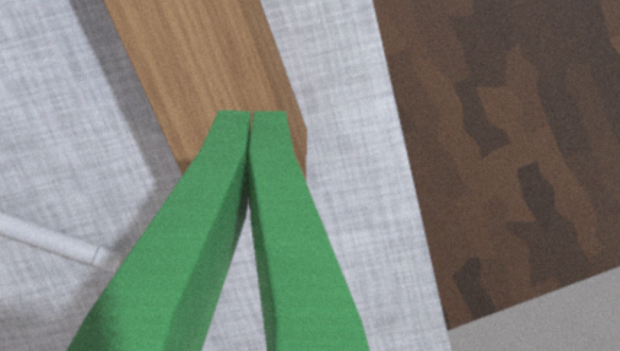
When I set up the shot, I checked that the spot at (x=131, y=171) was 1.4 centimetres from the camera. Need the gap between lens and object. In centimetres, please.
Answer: Roughly 29.8 centimetres. The 1.4 centimetres figure must have the wrong number or unit.
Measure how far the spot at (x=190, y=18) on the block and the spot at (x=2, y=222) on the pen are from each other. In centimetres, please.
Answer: 15.4 centimetres.
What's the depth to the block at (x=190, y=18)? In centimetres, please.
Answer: 21.5 centimetres.
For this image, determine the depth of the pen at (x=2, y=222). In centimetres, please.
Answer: 30.2 centimetres.
